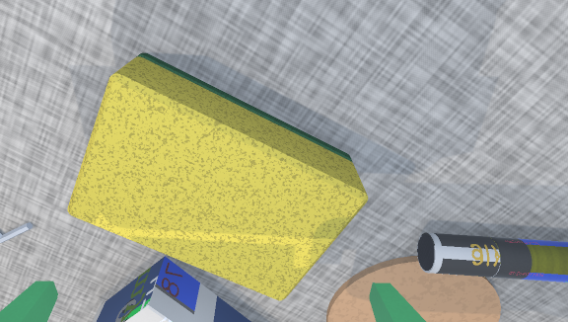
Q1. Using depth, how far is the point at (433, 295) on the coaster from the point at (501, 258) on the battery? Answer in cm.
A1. 4.3

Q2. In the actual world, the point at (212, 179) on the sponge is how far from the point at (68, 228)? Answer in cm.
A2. 10.3

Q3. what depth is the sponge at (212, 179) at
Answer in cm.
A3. 12.8

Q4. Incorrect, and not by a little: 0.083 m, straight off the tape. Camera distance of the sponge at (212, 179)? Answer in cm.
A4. 8.3

